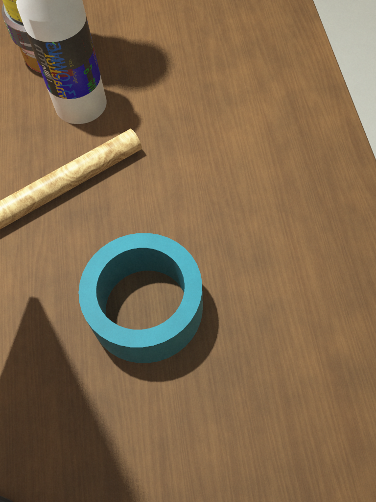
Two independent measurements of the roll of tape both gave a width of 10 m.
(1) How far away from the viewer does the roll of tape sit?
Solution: Its depth is about 48.7 cm.
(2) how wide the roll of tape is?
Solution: It looks closer to 10.3 cm, so I'd double-check that 10 m.
